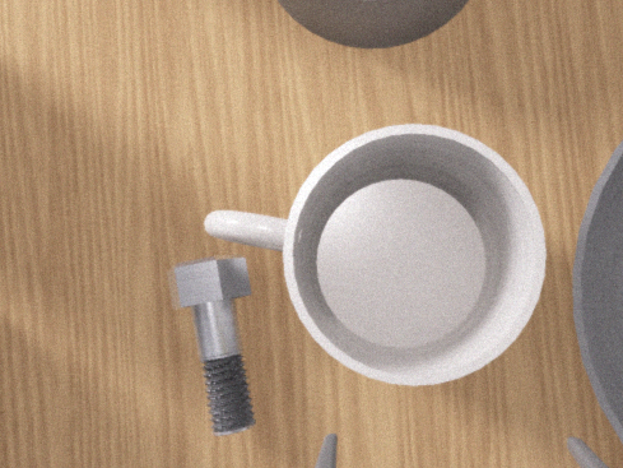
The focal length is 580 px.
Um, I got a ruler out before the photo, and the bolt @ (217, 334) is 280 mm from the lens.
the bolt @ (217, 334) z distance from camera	280 mm
